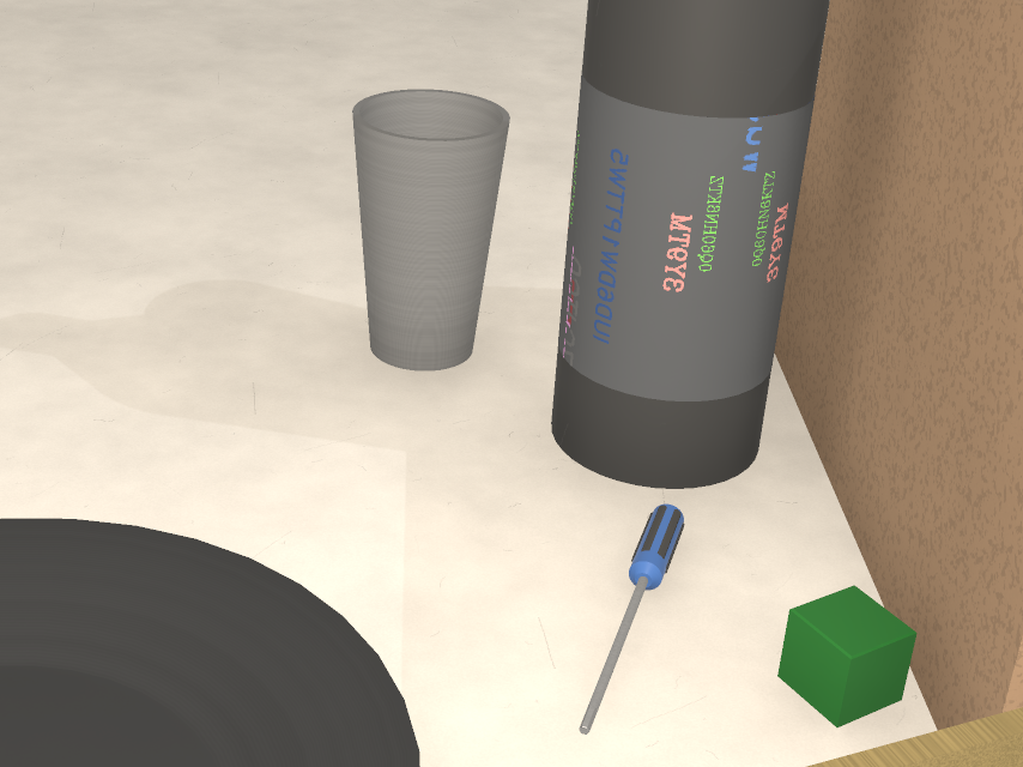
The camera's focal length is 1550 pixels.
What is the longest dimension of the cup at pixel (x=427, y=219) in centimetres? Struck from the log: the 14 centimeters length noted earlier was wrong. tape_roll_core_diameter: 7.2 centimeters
12.4 centimetres
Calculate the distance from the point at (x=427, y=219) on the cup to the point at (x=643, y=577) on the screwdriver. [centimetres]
18.8 centimetres
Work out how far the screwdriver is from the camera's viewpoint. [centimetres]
54.8 centimetres
